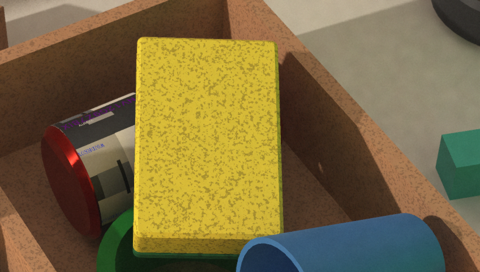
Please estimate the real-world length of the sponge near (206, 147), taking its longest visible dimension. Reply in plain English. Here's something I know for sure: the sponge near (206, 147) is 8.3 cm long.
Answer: 8.3 cm end to end.
